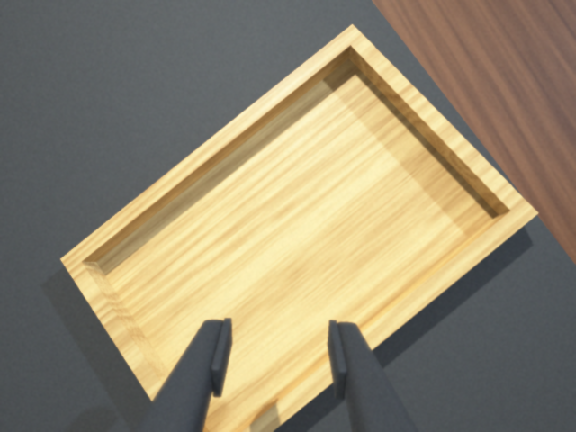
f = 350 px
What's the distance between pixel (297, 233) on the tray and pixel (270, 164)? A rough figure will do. around 0.04 meters
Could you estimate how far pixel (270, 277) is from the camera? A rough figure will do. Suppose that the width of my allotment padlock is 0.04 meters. around 0.16 meters
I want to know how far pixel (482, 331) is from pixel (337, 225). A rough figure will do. around 0.08 meters
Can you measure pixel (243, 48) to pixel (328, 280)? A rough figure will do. around 0.12 meters
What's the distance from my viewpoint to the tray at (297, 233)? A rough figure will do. around 0.16 meters
